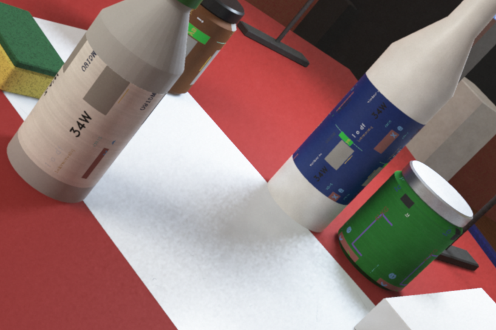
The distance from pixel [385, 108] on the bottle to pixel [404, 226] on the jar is 0.118 m.
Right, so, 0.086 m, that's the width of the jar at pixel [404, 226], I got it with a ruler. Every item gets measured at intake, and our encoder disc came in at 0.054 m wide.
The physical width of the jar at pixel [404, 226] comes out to 0.086 m.
